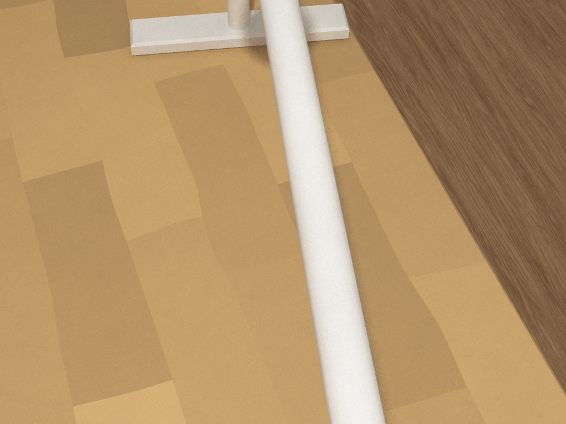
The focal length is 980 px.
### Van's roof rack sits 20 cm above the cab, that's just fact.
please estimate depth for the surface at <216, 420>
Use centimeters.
Approx. 53.7 cm

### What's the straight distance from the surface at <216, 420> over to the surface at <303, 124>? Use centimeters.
Approx. 24.1 cm

